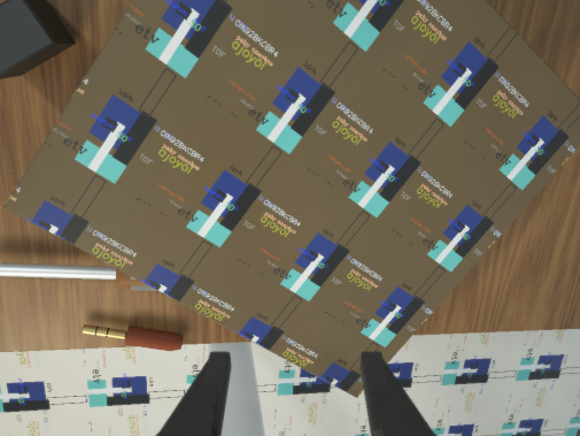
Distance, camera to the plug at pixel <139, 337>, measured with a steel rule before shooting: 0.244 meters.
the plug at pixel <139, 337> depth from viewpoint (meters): 0.244
